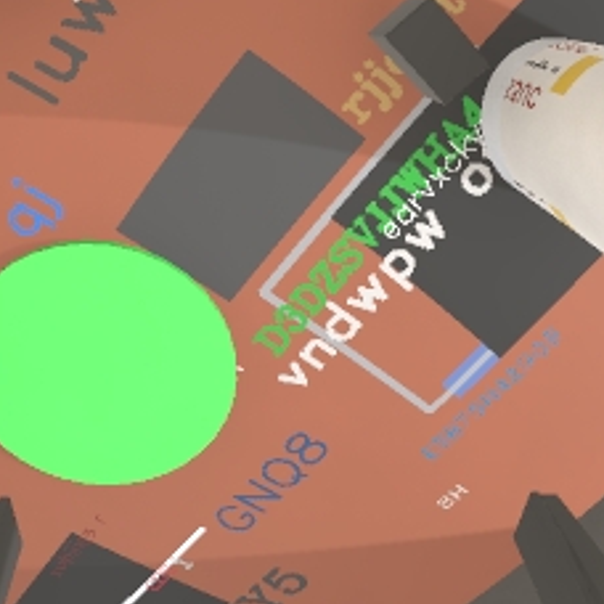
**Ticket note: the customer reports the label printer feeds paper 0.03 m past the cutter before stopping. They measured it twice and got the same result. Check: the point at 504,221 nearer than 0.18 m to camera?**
Nope.

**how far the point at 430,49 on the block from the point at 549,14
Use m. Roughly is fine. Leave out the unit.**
0.06

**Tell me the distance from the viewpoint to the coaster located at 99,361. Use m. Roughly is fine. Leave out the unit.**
0.22

